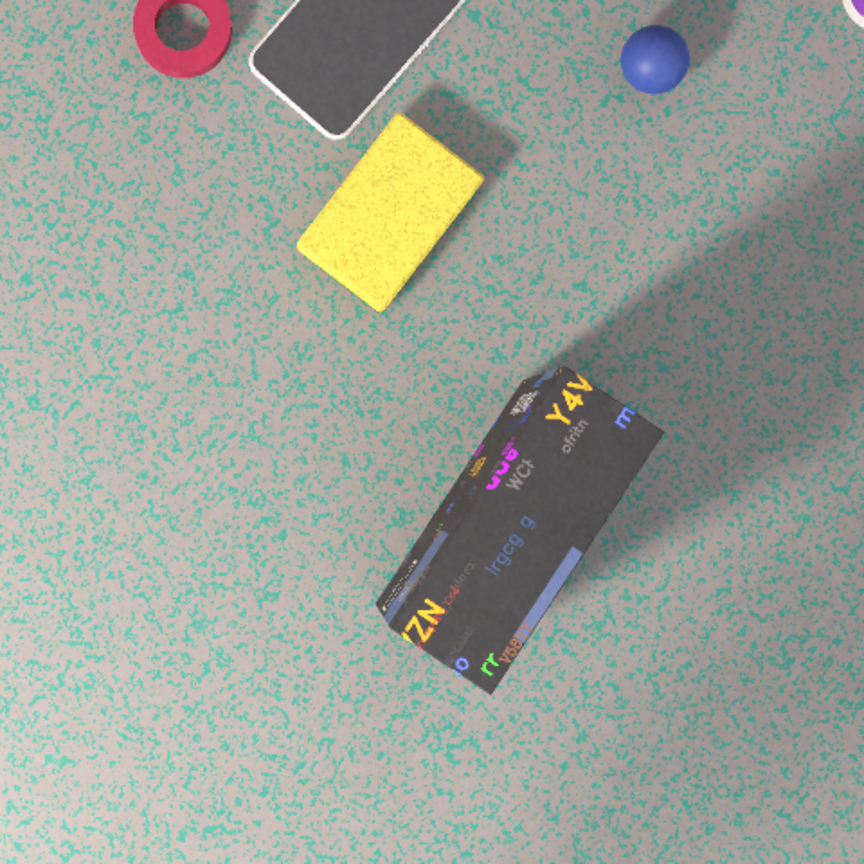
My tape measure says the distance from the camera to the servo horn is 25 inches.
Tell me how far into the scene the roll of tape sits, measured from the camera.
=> Close to 47.8 inches.
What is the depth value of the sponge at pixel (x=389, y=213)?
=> It's 47.4 inches away.
